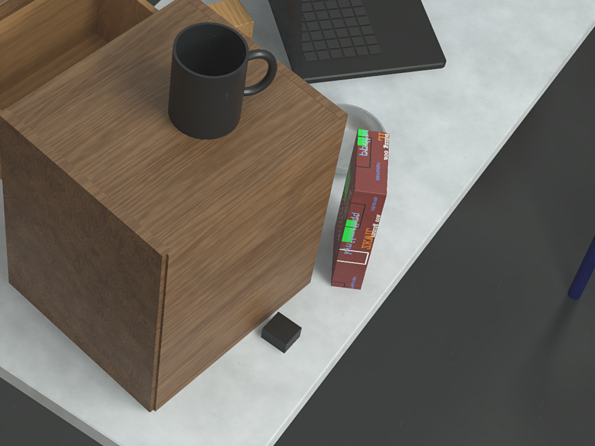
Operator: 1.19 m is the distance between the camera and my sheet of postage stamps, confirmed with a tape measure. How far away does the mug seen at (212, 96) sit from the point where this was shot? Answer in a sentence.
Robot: The range from the camera to the mug seen at (212, 96) is 1.5 m.
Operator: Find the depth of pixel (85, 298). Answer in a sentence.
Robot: Pixel (85, 298) sits 1.65 m from the camera.
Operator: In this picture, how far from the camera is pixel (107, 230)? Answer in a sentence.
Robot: The distance between the lens and pixel (107, 230) is 1.51 m.
